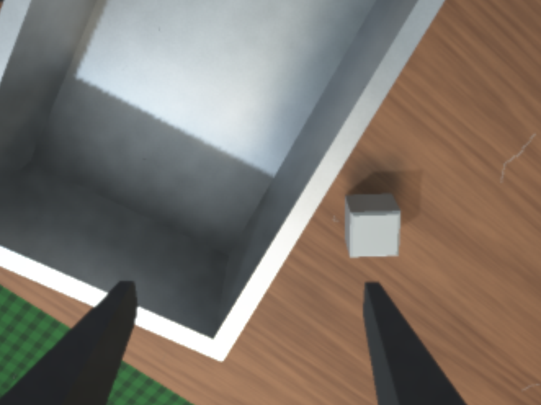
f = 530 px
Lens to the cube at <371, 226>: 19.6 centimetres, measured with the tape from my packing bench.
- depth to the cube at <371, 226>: 19.6 centimetres
